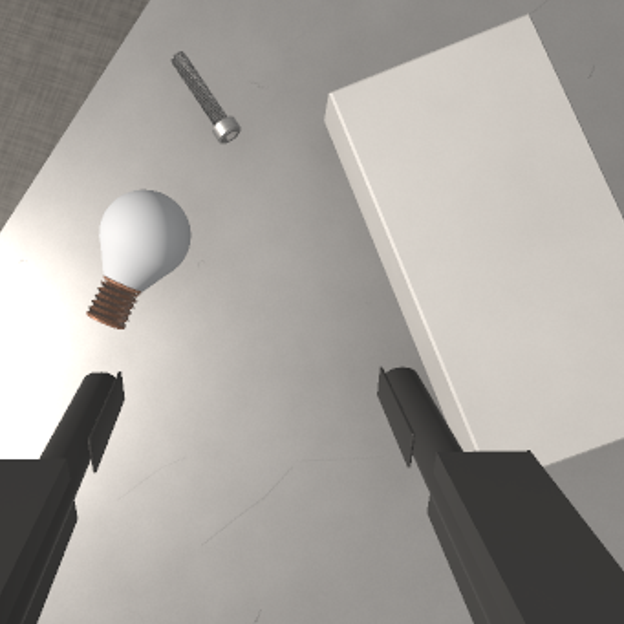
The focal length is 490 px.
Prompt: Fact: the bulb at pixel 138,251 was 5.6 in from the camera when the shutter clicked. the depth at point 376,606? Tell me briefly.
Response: 6.7 in from the camera.

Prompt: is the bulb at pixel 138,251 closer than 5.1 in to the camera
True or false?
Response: False

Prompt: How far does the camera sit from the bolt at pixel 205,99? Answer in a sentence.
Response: It's 6.5 in away.

